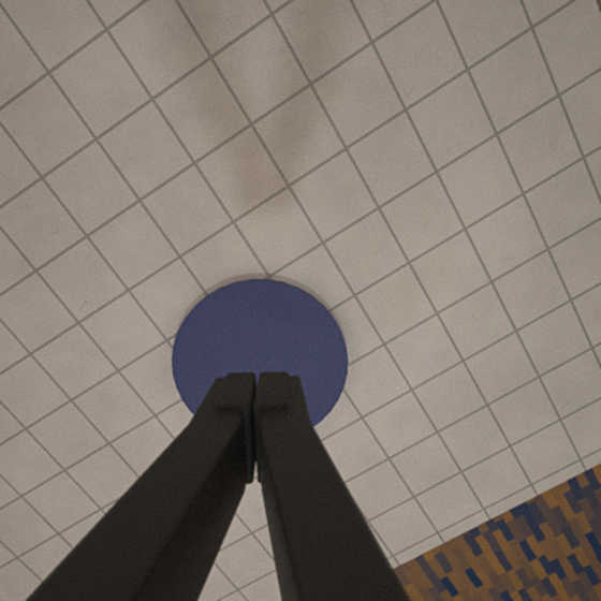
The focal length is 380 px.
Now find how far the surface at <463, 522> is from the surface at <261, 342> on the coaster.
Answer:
About 160 millimeters apart.
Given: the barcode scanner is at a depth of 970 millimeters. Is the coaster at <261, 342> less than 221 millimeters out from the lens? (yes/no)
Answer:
yes
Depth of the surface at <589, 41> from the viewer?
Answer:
Maybe 161 millimeters.
